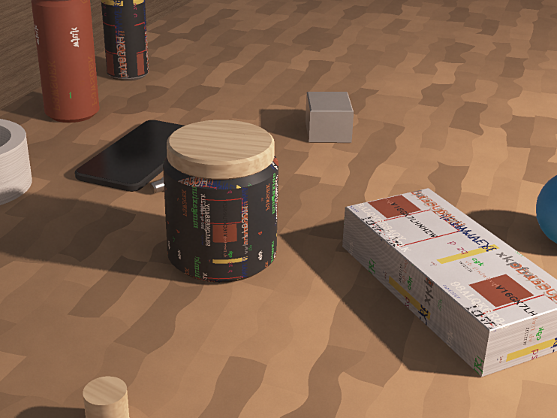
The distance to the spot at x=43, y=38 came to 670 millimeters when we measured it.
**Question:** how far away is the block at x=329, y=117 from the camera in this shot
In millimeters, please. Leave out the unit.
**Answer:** 669

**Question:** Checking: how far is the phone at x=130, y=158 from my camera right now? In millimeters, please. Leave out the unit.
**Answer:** 632

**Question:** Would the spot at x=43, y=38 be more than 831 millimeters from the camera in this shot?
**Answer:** No

